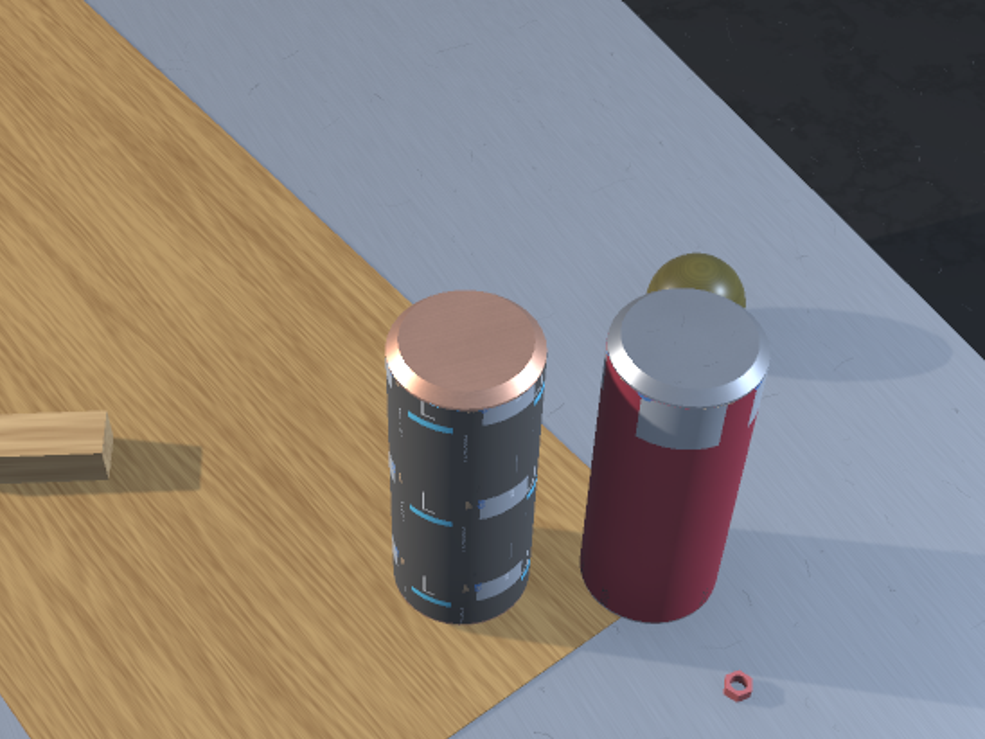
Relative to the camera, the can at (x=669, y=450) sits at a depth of 0.51 m.
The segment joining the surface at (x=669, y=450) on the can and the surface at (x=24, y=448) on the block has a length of 0.27 m.
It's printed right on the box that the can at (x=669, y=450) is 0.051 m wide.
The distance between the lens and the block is 0.625 m.
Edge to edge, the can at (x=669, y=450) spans 0.051 m.
